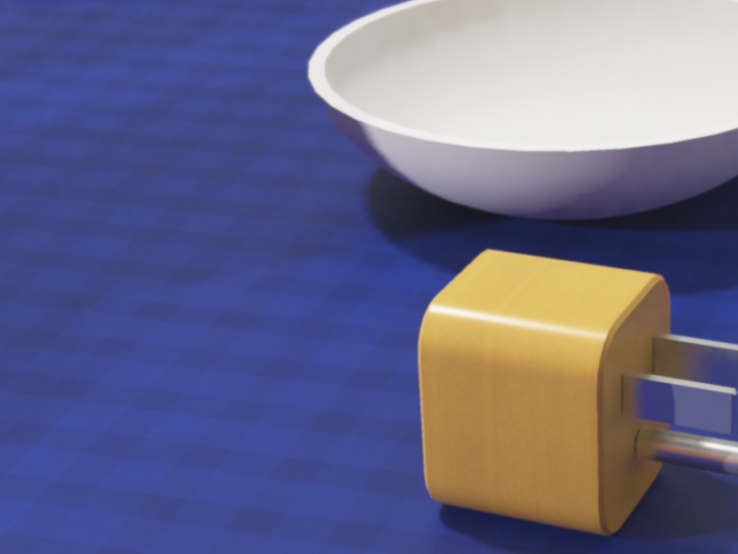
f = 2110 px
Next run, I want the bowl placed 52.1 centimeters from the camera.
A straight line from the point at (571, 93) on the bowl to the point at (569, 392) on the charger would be 17.4 centimeters long.
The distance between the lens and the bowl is 45 centimeters.
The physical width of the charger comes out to 4.4 centimeters.
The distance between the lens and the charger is 28.6 centimeters.
